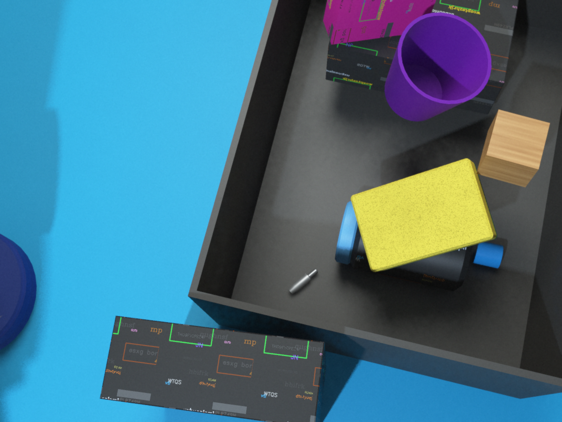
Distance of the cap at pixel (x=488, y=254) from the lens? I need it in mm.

723 mm.

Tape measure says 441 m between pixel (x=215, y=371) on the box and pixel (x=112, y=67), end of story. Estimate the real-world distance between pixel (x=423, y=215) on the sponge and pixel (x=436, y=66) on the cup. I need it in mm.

143 mm.

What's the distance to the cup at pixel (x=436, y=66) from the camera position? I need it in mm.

682 mm.

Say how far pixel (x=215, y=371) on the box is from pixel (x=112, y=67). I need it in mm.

Roughly 441 mm. The 441 m figure must have the wrong number or unit.

